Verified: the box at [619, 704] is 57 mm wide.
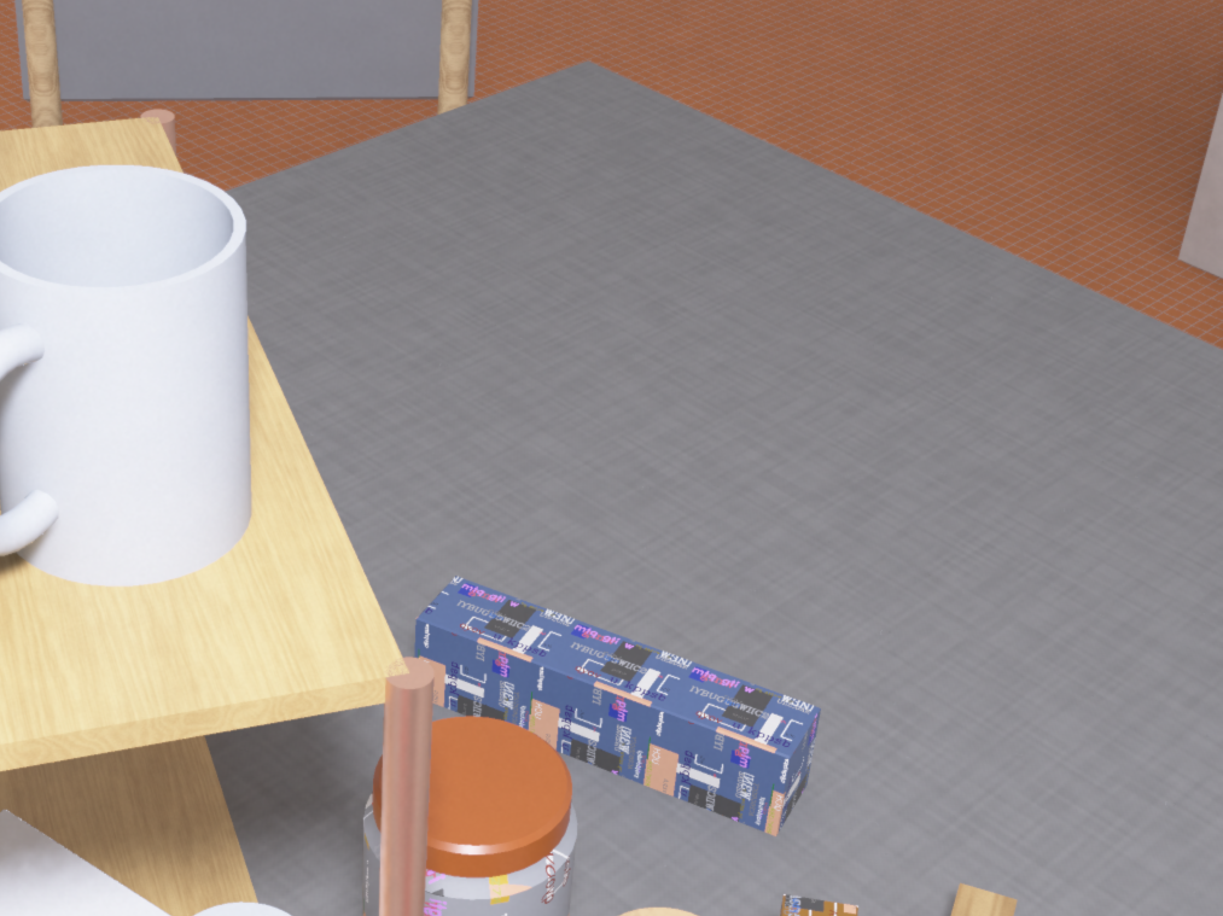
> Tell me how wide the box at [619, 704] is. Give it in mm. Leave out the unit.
57
